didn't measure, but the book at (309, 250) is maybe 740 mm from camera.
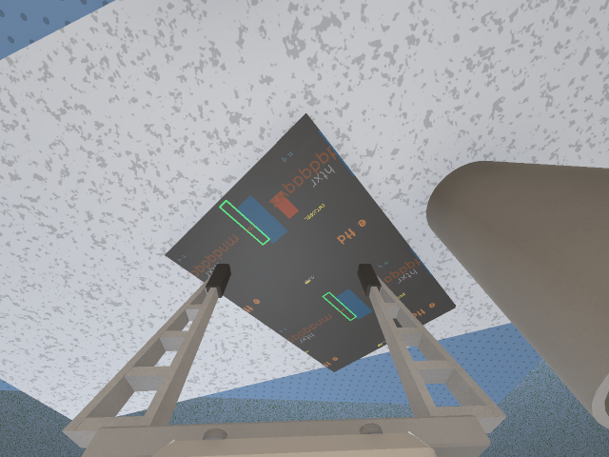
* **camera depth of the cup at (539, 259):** 68 mm
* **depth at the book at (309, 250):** 140 mm
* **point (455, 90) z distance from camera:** 110 mm
